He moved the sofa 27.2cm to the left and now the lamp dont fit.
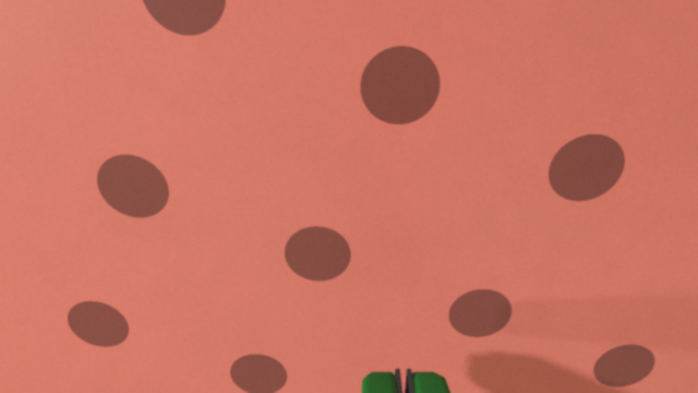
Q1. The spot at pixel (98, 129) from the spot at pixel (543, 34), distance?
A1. Roughly 7.3cm.

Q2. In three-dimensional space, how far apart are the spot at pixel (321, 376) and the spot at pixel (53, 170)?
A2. Roughly 6.7cm.

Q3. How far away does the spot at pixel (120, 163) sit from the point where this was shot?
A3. Roughly 8.6cm.

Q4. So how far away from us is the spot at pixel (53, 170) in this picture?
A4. Roughly 8.7cm.

